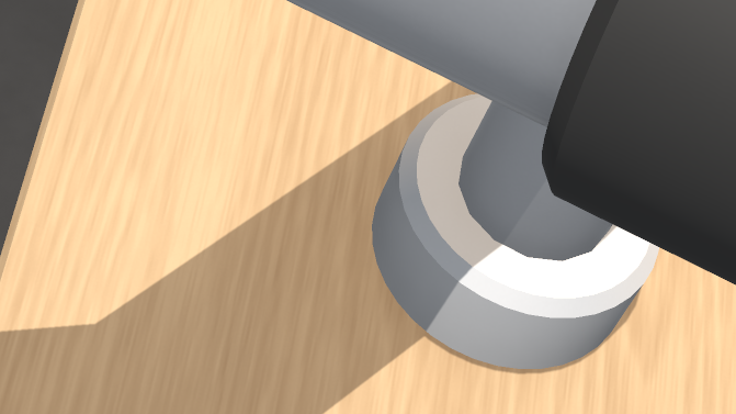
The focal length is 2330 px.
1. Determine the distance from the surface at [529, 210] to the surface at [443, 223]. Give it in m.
About 0.026m apart.
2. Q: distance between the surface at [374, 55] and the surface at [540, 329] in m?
Somewhere around 0.121m.
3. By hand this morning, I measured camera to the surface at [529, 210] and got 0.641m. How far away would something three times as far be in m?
That would be 1.923m.
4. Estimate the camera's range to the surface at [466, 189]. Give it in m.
The depth is 0.658m.
